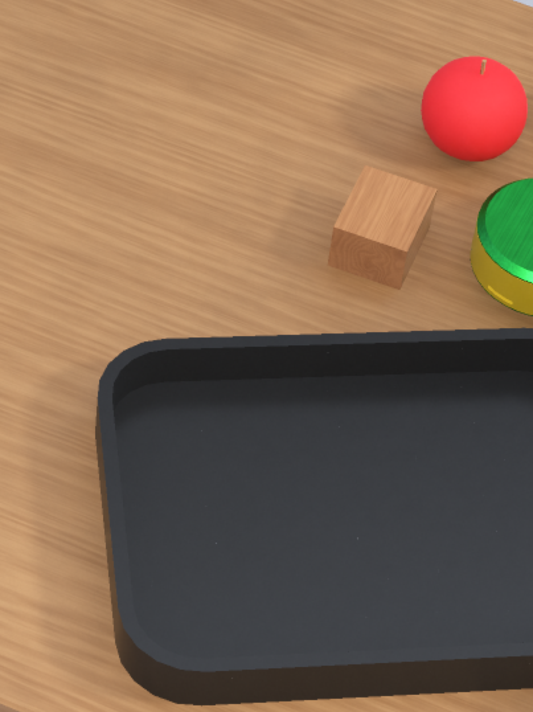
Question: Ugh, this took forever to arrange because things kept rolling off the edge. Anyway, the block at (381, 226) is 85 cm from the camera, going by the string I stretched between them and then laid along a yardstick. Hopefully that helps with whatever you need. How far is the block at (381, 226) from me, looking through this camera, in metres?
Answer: 0.85 m

